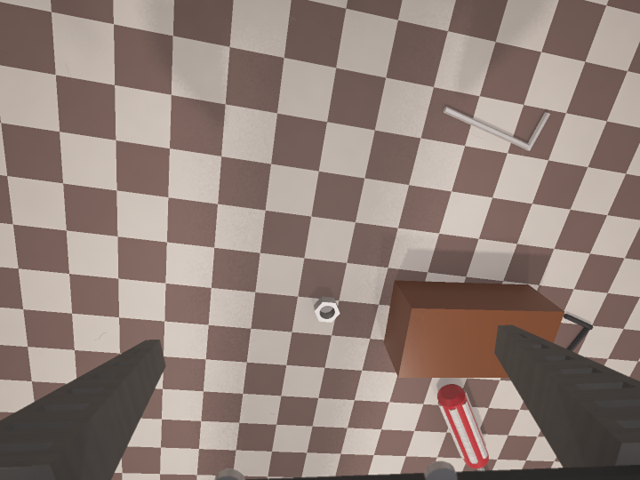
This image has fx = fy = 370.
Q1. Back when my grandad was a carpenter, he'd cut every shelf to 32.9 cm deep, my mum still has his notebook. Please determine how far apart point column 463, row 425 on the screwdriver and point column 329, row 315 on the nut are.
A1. 11.7 cm

